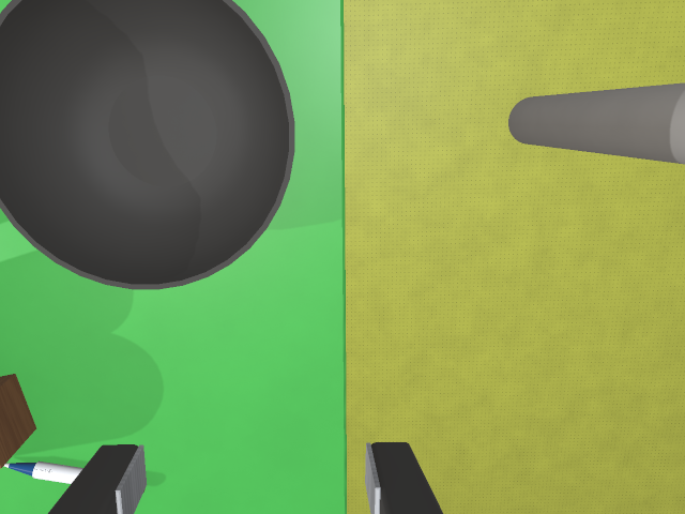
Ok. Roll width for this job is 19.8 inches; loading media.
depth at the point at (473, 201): 42.8 inches
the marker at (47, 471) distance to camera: 14.1 inches
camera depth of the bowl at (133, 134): 12.2 inches
